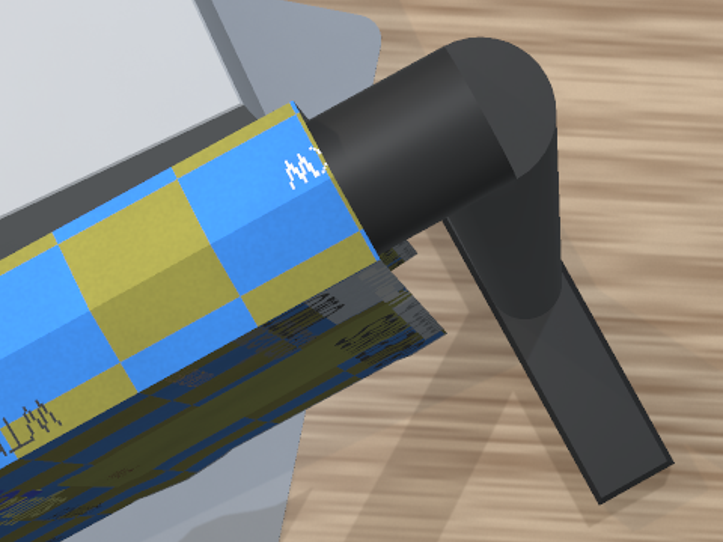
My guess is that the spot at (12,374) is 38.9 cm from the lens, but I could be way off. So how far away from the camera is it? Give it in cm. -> 41.6
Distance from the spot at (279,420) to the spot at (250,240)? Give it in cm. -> 18.4
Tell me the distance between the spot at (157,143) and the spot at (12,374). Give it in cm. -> 40.1
